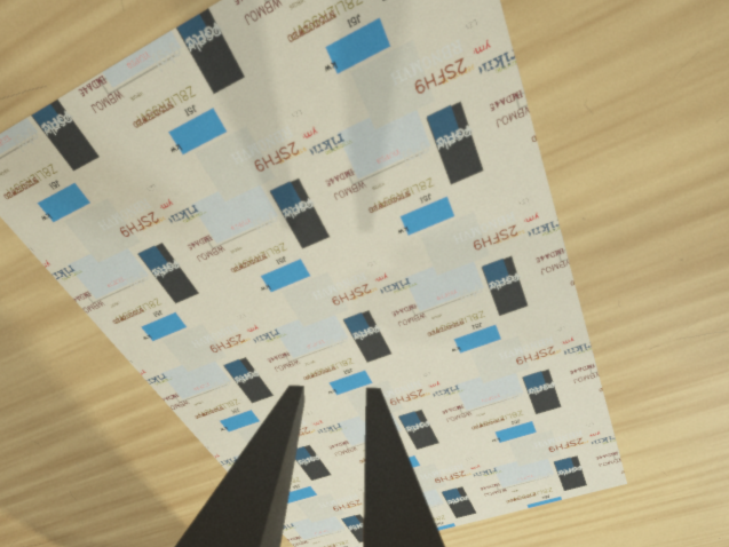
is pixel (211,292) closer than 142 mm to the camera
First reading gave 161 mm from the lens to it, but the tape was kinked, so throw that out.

No.

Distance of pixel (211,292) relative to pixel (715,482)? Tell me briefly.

298 mm or so.

